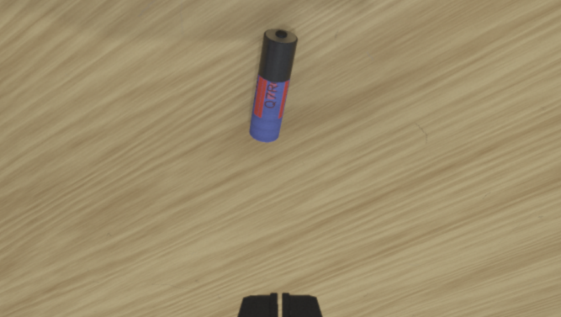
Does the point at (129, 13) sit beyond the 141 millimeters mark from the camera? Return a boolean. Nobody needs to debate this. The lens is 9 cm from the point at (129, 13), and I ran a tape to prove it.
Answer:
false
